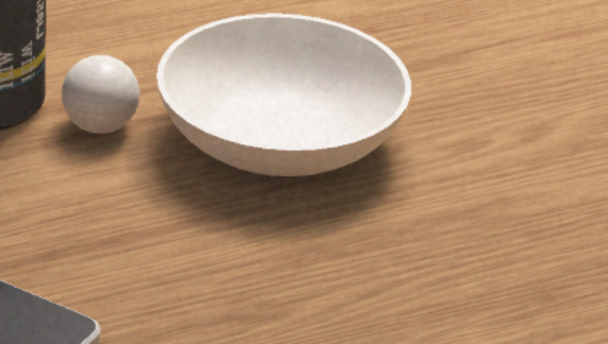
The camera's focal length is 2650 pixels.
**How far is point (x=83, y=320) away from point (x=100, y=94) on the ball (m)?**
0.16

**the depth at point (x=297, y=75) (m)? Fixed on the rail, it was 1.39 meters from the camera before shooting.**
1.39

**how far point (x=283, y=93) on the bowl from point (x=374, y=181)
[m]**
0.08

